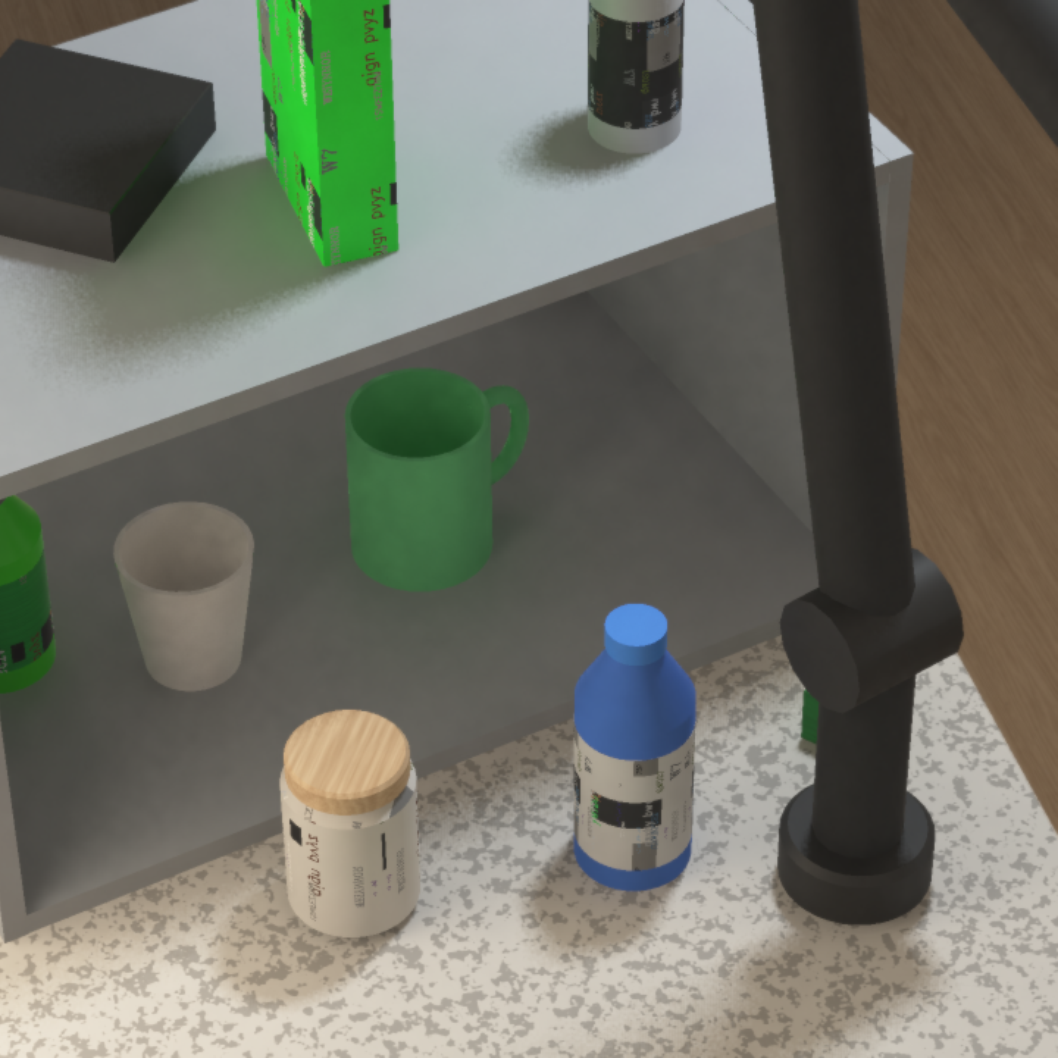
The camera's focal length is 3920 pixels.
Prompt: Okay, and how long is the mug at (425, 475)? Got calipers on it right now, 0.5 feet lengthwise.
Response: 0.5 feet

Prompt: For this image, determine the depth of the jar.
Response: 7.9 feet

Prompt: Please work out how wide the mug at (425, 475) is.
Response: 0.3 feet

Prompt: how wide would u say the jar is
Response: 0.3 feet

